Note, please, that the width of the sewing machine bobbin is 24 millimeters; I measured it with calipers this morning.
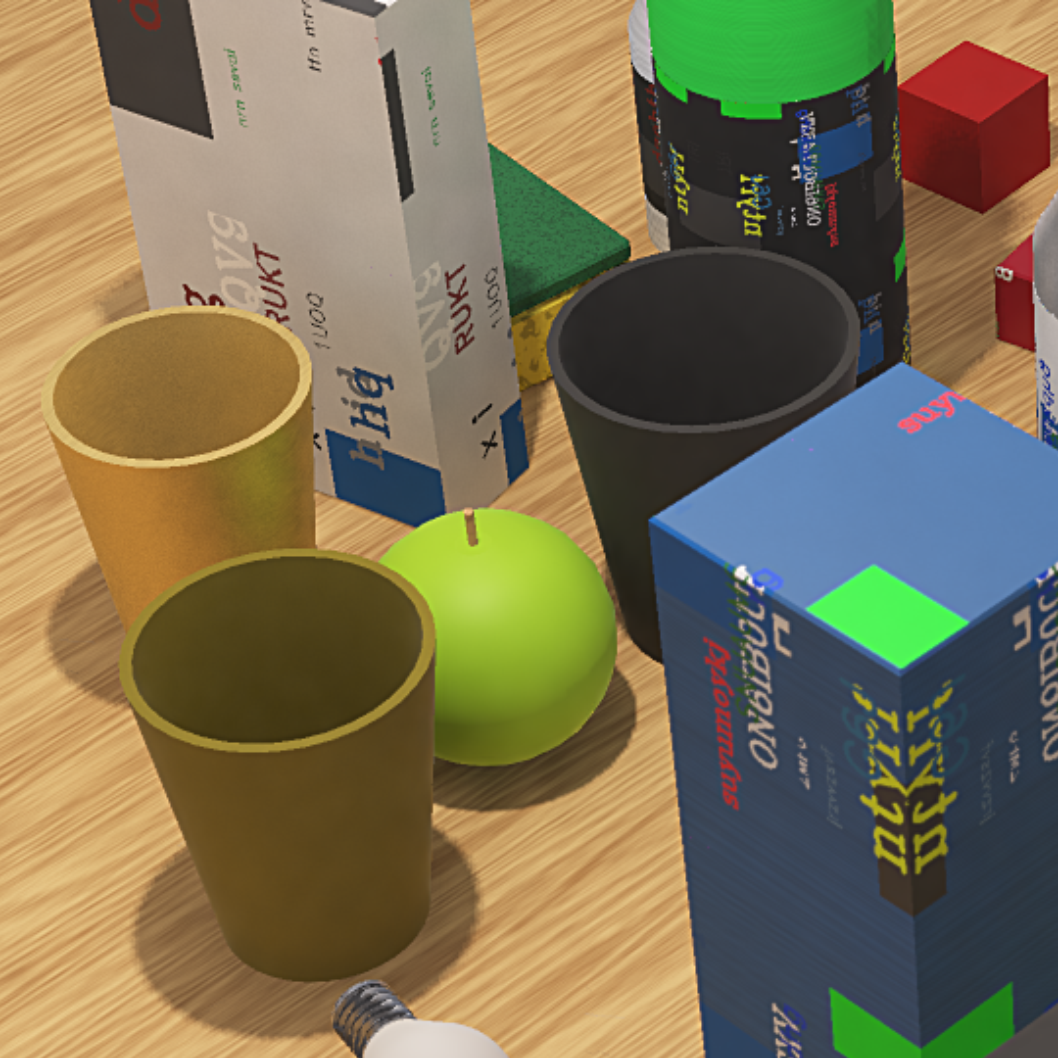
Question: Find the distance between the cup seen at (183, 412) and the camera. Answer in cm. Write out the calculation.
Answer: Real size ≈ 6.4 cm
Opposite edges: (75, 495), (313, 404)
Size in pixels = √((313 - 75)² + (495 - 404)²) = 255 px
Focal length ≈ 4310 px
Distance = focal length × real size / size in pixels = 4310 × 6.4 / 255 = 108.2 cm
